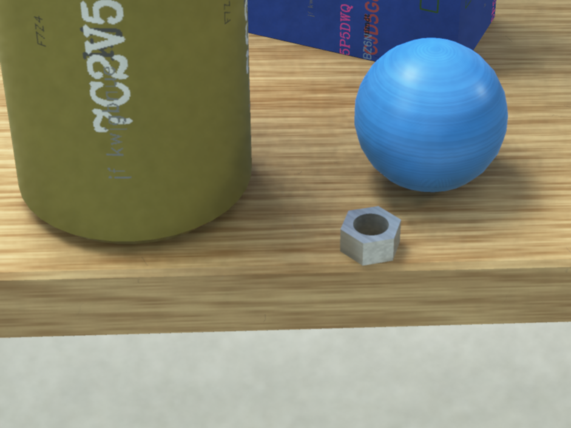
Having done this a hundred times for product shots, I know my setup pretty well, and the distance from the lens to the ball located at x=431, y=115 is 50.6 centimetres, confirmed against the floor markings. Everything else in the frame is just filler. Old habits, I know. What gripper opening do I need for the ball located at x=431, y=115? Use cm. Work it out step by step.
Depth ≈ 50.6 cm (from the question)
Endpoints: (354, 114), (507, 114)
Span in pixels = 507 - 354 = 153 px
Focal length ≈ 1400 px
Physical span = depth * span in pixels / focal length = 50.6 * 153 / 1400 = 5.5 cm
